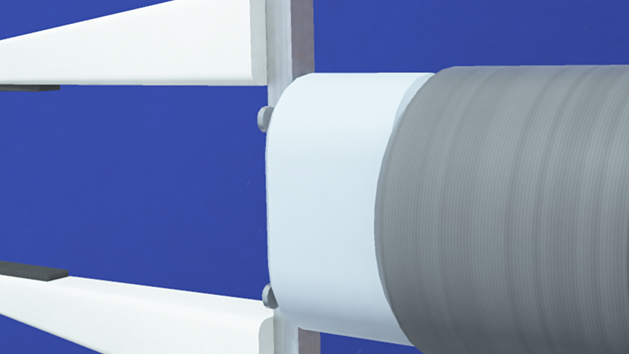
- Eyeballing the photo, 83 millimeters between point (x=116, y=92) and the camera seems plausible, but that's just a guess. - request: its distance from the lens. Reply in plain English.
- Close to 1312 millimeters.
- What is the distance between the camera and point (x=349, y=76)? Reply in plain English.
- It's 223 millimeters away.
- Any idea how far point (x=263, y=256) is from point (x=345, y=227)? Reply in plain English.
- They're about 1067 millimeters apart.
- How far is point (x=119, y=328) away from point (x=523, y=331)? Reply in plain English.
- roughly 104 millimeters
